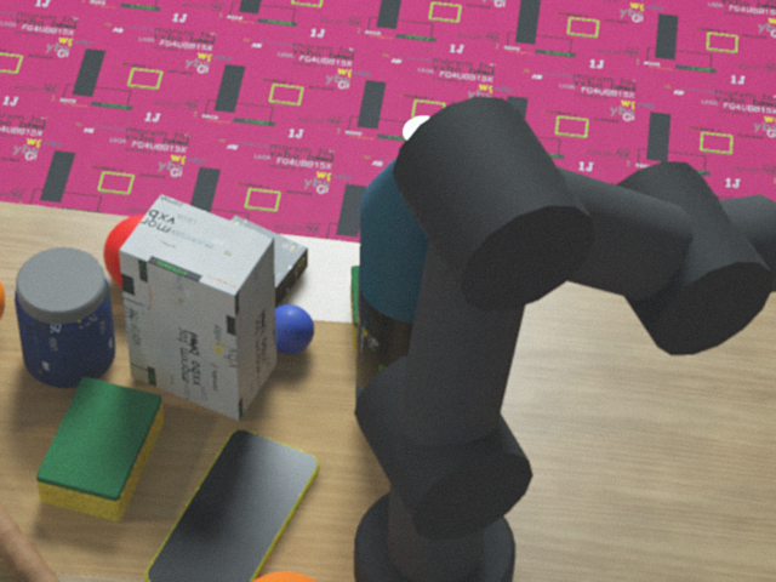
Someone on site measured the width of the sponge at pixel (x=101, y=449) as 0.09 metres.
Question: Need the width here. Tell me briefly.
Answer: Based on your figure, 0.09 metres.

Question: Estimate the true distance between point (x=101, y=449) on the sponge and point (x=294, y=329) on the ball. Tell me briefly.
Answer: Straight line: 0.23 metres.

